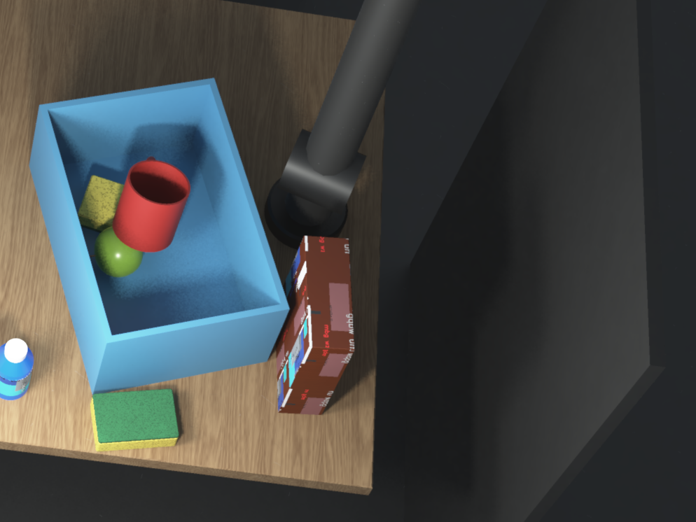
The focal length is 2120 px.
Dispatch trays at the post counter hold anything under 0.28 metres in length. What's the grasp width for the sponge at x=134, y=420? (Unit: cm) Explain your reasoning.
Depth ≈ 293.1 cm
Endpoints: (132, 391), (136, 448)
Apparent span = √((136 - 132)² + (448 - 391)²) = 57 px
Physical span = depth · apparent span / focal length = 293.1 · 57 / 2120 = 7.9 cm
